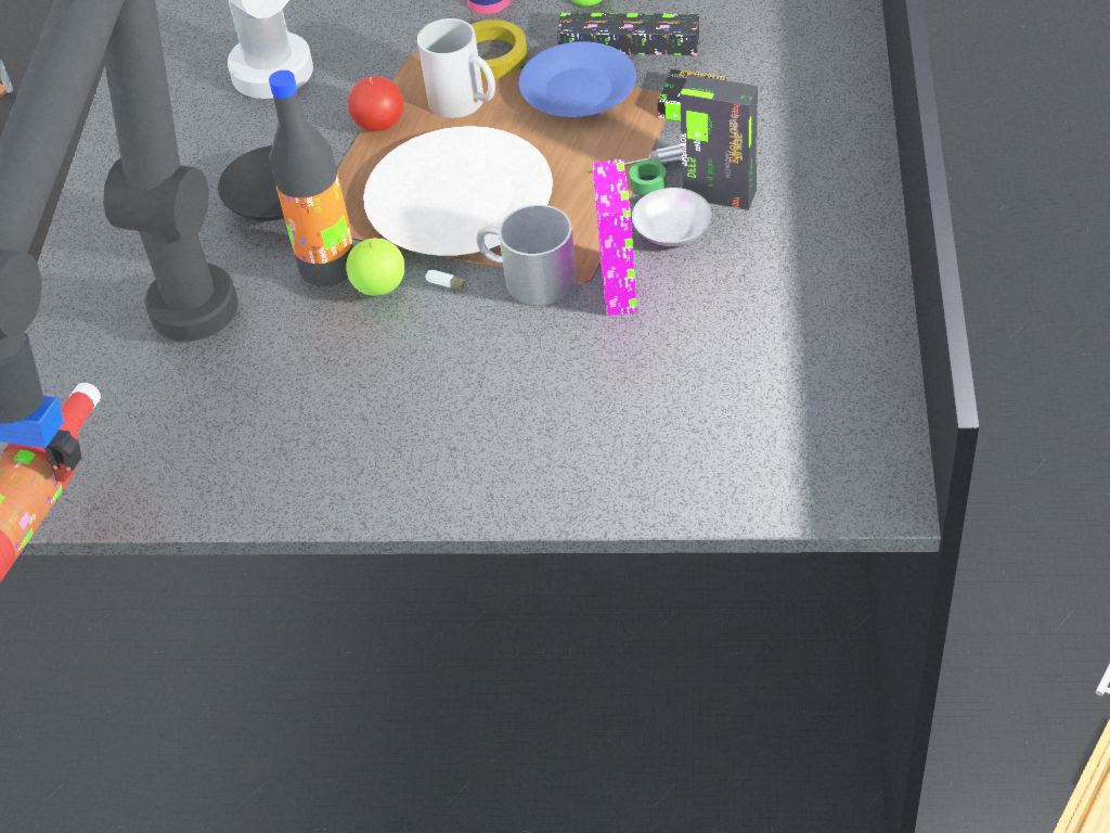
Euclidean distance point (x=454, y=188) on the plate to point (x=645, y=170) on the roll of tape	0.25 m.
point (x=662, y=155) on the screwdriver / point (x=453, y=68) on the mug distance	0.31 m.
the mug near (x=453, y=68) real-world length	0.13 m.
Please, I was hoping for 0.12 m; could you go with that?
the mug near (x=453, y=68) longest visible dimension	0.13 m.
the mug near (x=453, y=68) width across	0.09 m.
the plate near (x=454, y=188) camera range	2.32 m.
